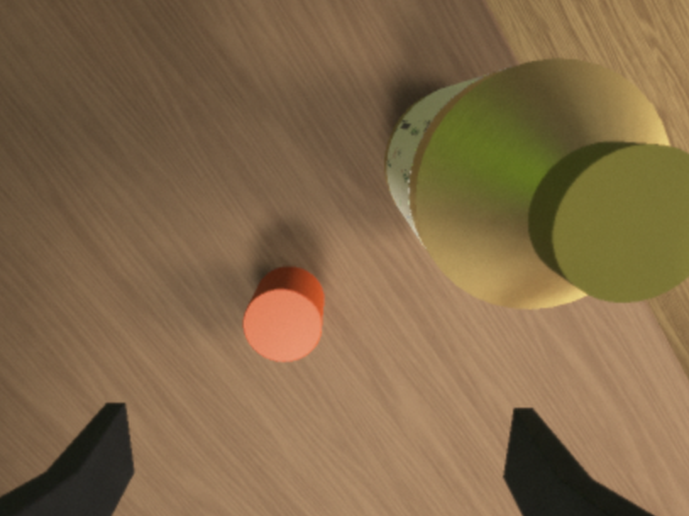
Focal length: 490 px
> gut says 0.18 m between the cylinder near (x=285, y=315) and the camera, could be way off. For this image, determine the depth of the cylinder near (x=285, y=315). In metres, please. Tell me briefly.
In camera coordinates, the cylinder near (x=285, y=315) has a depth of 0.22 m.
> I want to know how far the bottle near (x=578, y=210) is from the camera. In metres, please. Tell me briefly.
In camera coordinates, the bottle near (x=578, y=210) has a depth of 0.09 m.
